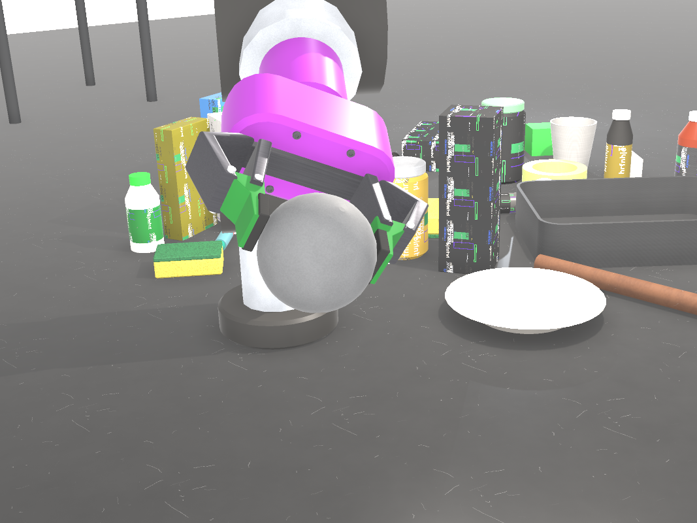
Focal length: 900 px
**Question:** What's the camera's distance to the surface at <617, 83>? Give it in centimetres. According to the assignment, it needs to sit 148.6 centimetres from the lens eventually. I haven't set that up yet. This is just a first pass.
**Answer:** Close to 253.4 centimeters.

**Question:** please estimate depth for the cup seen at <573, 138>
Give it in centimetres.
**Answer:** The camera is 162.7 centimeters from the cup seen at <573, 138>.

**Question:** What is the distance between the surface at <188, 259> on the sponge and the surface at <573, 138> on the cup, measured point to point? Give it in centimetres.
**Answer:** Roughly 77.1 centimeters.

